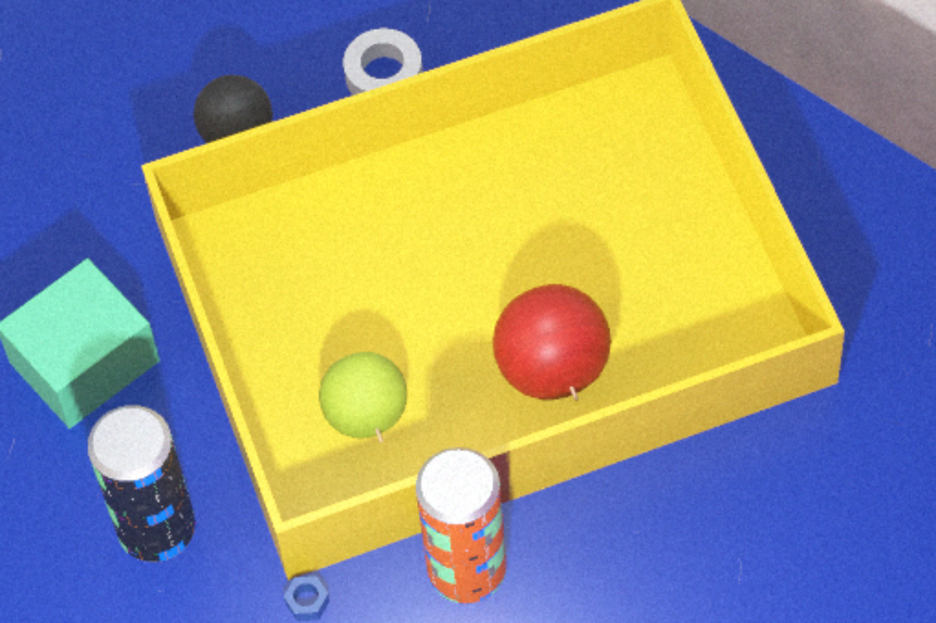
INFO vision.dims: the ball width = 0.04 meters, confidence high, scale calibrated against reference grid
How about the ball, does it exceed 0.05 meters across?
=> No.
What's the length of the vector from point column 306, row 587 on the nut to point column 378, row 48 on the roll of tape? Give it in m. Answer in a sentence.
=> I get 0.33 meters.
